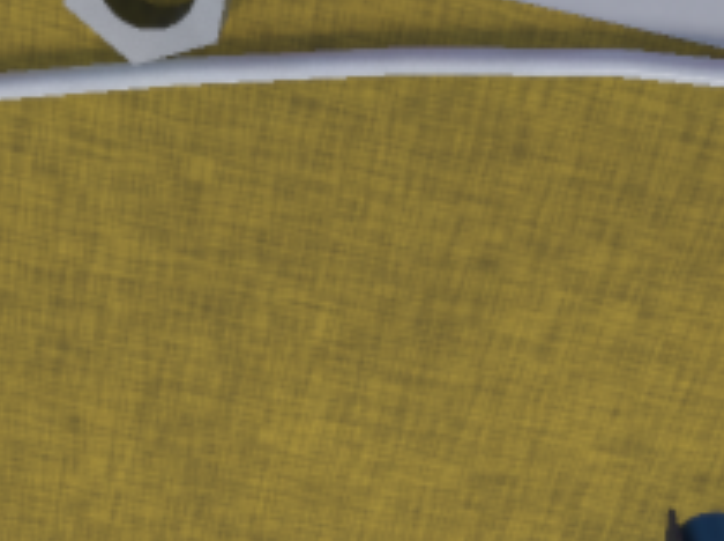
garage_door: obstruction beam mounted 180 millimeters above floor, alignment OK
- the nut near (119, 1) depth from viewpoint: 282 millimeters
